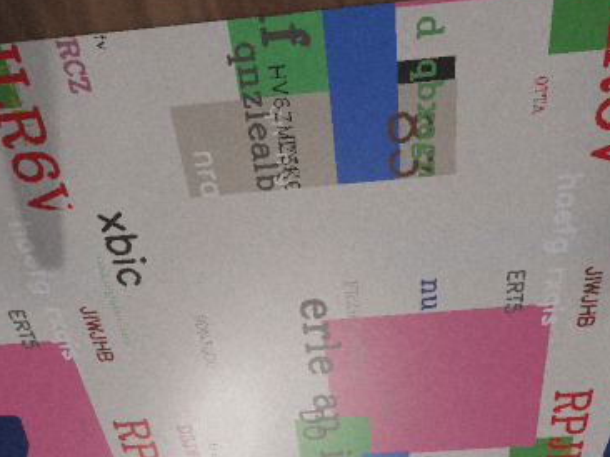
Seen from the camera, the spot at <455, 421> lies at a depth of 0.13 m.
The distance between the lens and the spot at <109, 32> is 0.09 m.
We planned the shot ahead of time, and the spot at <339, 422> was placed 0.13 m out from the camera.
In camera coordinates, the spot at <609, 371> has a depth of 0.12 m.
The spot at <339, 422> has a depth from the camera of 0.13 m.
